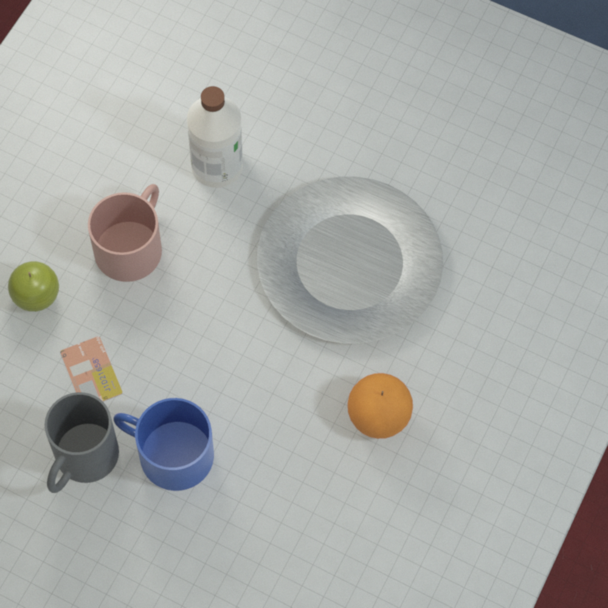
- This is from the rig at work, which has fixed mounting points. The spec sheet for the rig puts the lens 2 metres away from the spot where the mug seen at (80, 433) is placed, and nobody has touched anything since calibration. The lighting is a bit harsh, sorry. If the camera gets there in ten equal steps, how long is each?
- 0.2 metres
